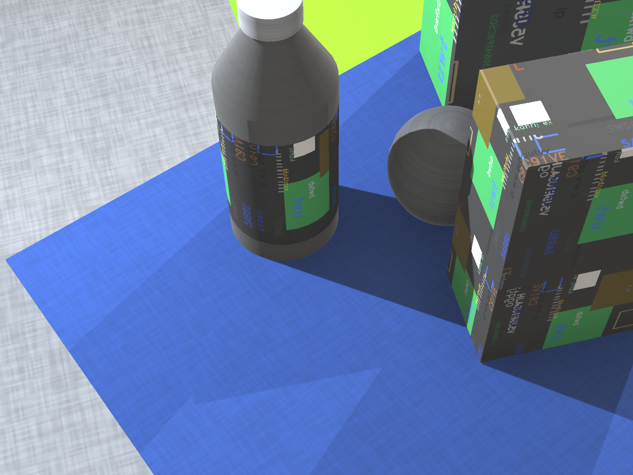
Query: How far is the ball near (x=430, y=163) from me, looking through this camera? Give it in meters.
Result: 0.518
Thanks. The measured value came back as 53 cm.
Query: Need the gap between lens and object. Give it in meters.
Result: 0.53
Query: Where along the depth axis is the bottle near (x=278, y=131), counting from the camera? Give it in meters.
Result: 0.478
